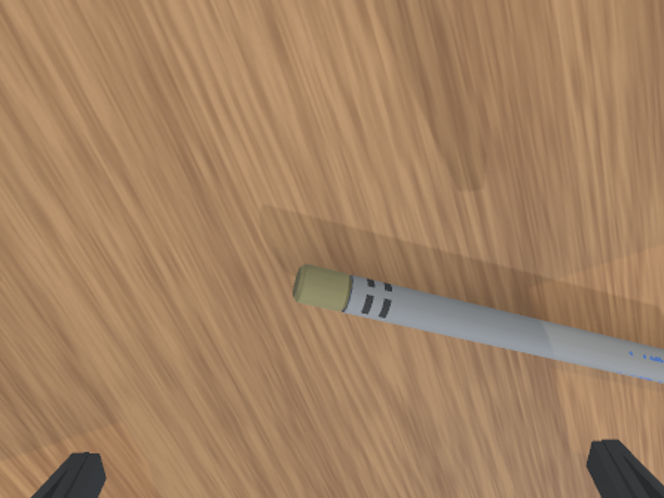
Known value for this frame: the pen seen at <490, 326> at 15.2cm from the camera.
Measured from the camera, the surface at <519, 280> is 15.7cm away.
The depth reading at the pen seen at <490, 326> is 15.2cm.
